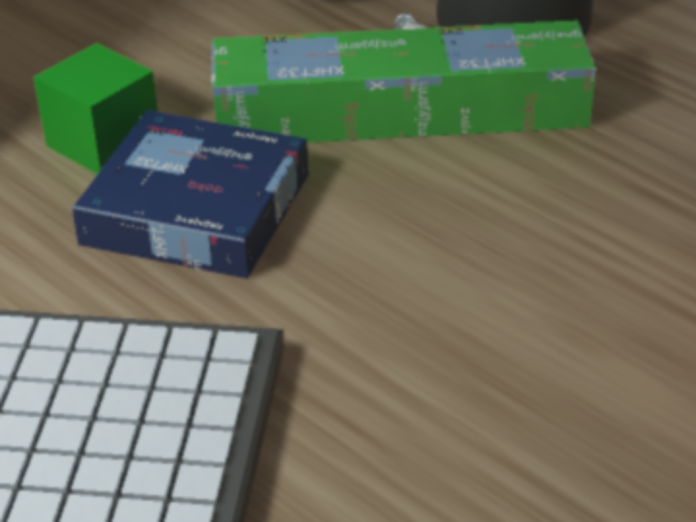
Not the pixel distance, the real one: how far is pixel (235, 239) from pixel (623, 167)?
approx 204 millimeters

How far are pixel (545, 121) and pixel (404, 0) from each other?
About 151 millimeters apart.

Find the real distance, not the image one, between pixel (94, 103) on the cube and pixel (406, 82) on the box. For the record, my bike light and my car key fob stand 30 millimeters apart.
About 152 millimeters, straight-line.

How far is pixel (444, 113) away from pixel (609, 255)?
121 millimeters

